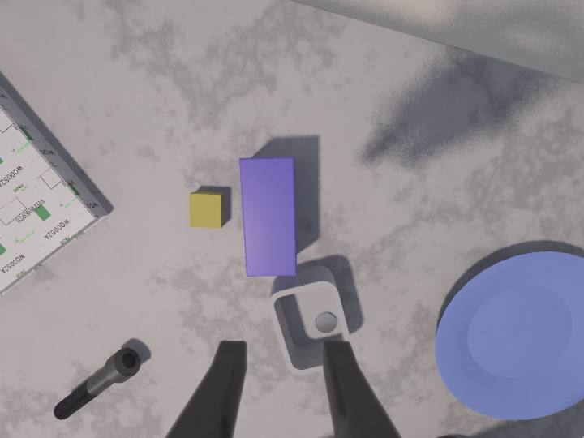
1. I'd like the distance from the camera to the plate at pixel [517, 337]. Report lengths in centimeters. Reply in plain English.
That's 29.7 cm.
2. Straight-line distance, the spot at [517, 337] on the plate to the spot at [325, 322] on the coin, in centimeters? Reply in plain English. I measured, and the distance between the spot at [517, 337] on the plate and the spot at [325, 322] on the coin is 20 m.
20 m can't be right. It looks like about 20.5 cm.
